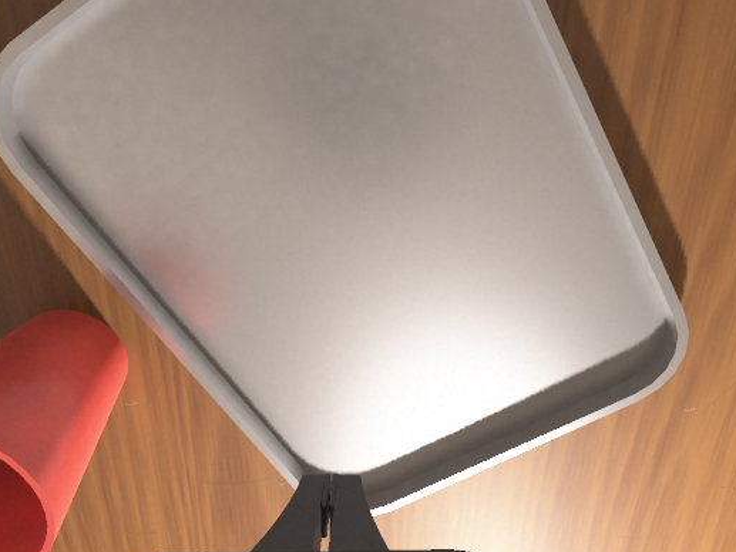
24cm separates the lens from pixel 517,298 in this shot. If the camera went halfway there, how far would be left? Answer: 12cm
